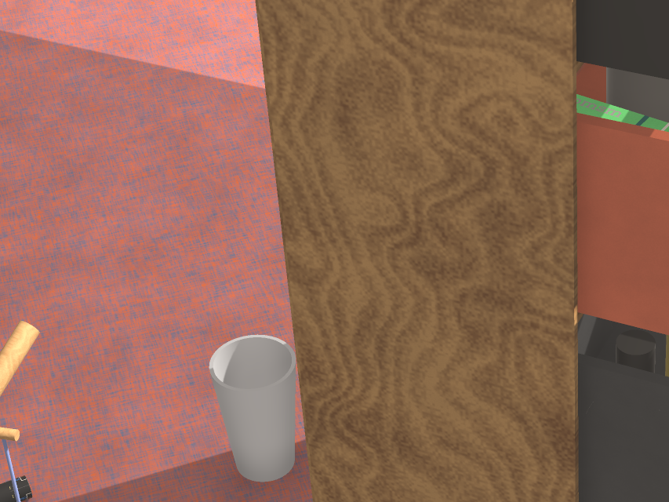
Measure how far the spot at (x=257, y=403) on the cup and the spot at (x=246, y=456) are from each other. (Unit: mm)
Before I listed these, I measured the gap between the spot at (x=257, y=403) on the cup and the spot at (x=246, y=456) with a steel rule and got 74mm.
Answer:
74
